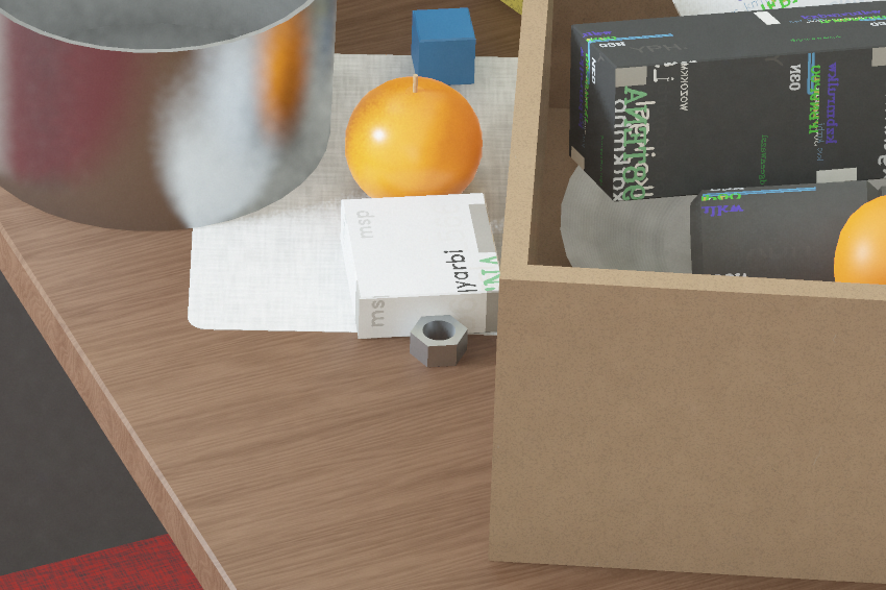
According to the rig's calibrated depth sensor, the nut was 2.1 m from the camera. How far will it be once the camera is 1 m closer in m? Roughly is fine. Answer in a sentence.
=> That comes to 1.1 m.
